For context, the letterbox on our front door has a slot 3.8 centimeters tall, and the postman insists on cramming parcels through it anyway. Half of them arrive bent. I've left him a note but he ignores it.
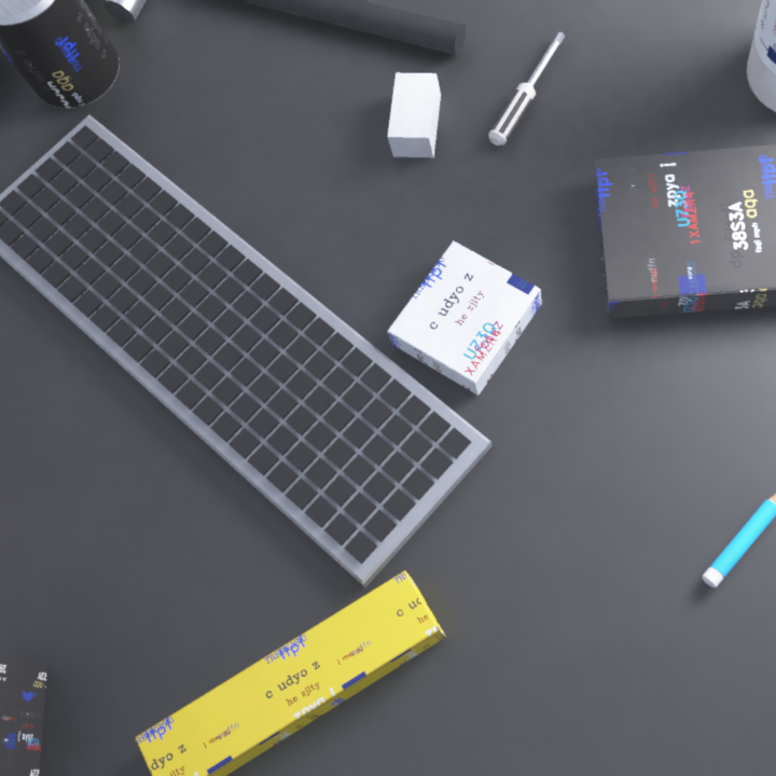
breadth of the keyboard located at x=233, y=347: 12.9 centimeters
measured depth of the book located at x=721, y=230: 74.9 centimeters
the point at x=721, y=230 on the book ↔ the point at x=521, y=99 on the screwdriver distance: 19.3 centimeters
